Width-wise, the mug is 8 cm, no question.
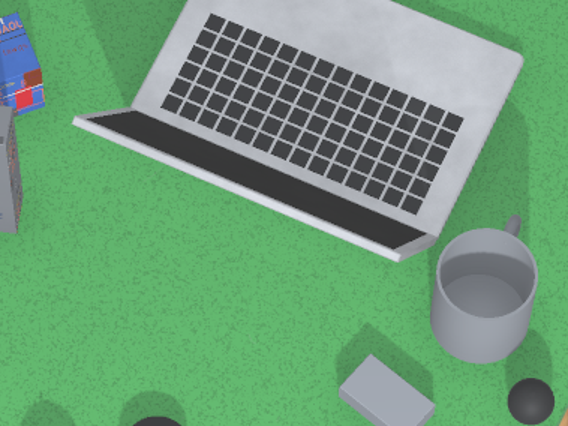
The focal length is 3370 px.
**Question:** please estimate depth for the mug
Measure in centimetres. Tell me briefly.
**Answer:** Depth: 272 cm.

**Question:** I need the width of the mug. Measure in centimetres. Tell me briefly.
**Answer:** From what you told me, 8 cm.

